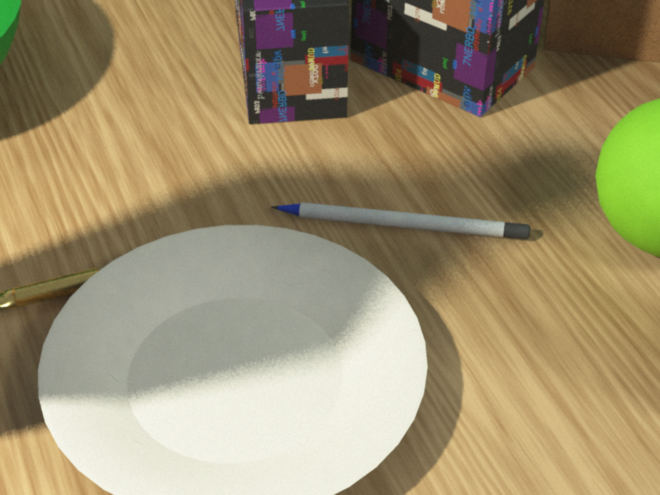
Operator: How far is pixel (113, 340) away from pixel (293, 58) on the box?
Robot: around 19.9 cm
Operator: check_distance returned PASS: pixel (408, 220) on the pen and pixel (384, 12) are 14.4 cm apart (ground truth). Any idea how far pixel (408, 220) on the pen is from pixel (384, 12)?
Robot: 14.4 cm
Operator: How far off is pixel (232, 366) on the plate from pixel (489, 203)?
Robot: around 17.8 cm
